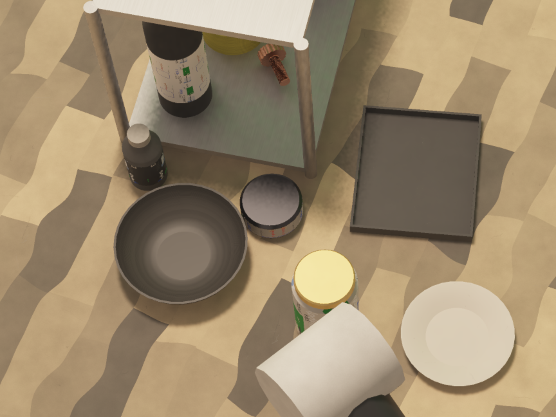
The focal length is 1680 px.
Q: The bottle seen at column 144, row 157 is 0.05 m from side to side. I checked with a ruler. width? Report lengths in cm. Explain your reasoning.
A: Real size = 5.0 cm (given)
No estimate is needed, so the answer is 5.0 cm.
